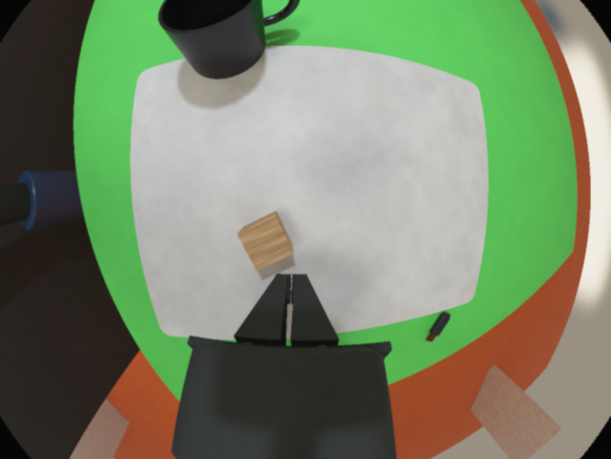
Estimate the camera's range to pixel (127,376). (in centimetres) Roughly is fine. Looks like 96 cm.
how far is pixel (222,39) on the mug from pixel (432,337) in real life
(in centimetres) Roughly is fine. Close to 39 cm.
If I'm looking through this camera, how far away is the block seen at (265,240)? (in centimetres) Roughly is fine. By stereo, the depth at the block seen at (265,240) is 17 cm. That's given as 17 cm.
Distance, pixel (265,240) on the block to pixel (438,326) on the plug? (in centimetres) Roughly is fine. 25 cm
